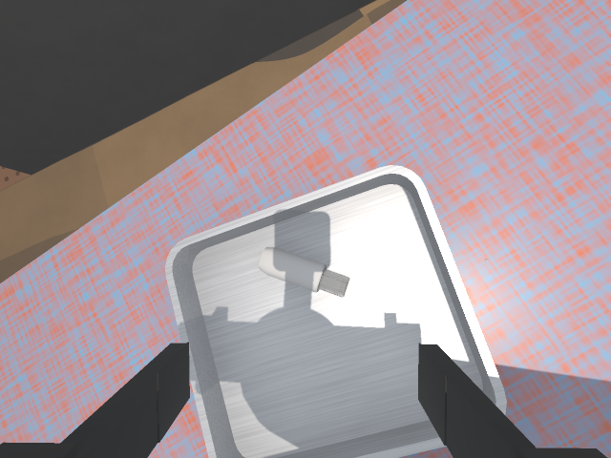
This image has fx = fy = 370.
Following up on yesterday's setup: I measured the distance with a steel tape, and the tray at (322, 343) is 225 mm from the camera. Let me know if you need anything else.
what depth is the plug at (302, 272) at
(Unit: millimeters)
220 mm.
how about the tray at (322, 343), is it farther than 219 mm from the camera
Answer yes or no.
Yes.
